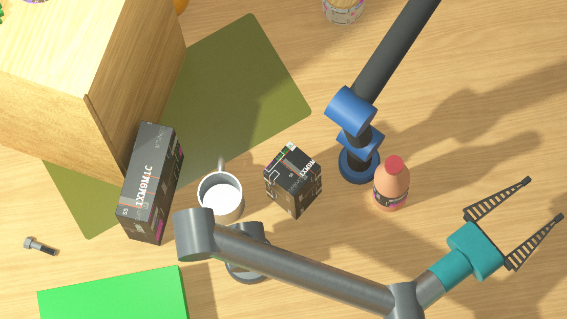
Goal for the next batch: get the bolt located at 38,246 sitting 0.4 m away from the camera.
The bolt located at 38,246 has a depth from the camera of 3 m.
